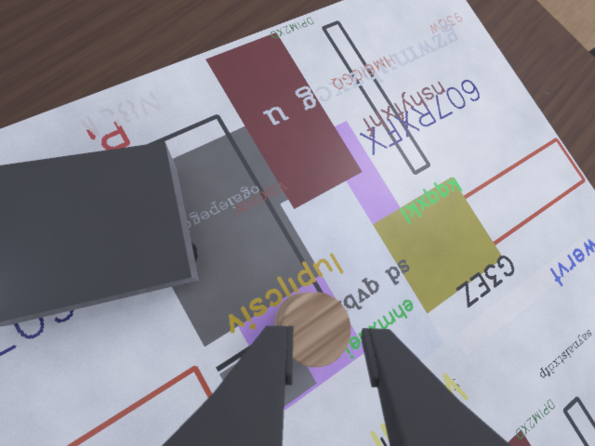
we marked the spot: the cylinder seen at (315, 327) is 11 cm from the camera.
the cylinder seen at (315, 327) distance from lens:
11 cm
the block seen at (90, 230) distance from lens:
9.8 cm
